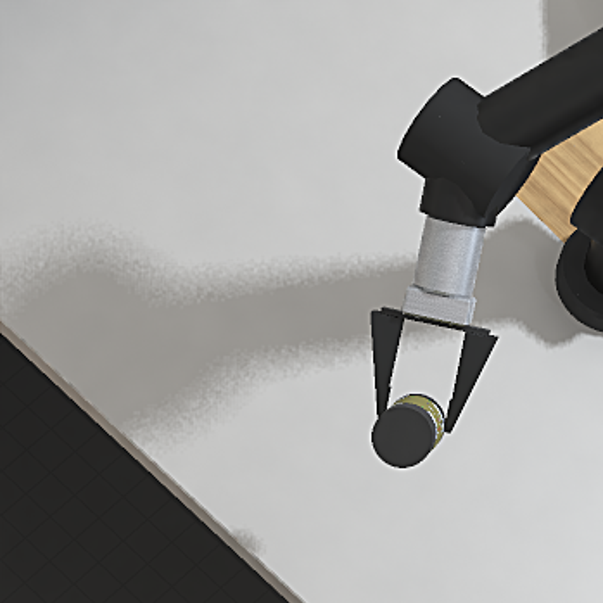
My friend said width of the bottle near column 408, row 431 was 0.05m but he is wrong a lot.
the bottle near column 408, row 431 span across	0.06m
